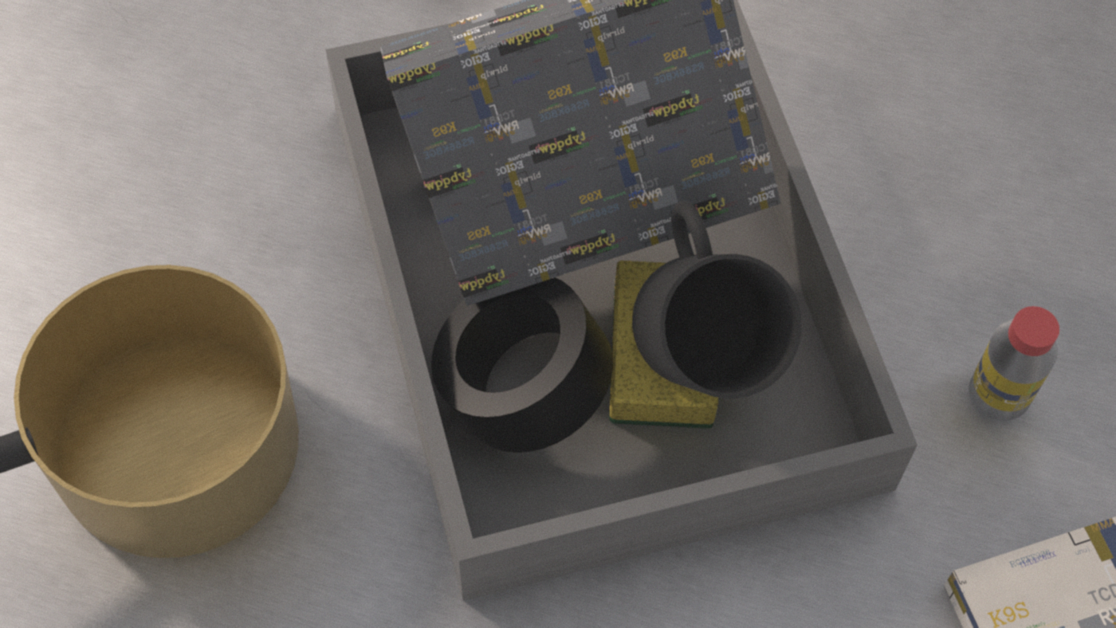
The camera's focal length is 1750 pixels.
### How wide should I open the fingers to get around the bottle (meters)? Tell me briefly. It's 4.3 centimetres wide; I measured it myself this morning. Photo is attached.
0.043 m

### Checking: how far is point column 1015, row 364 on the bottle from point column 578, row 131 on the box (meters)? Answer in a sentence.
It comes to 0.329 m.

